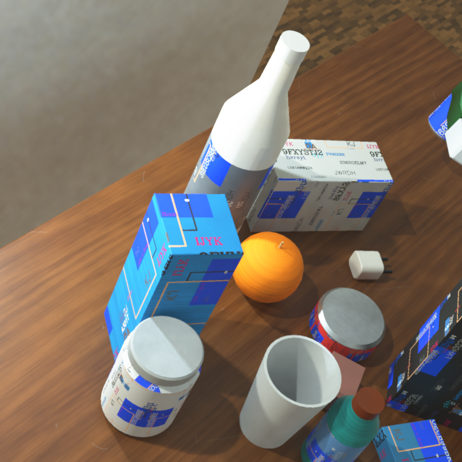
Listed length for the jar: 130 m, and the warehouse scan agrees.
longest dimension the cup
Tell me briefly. Around 124 mm long.
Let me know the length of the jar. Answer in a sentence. That 130 m doesn't fit this picture. I'd estimate 126 mm.
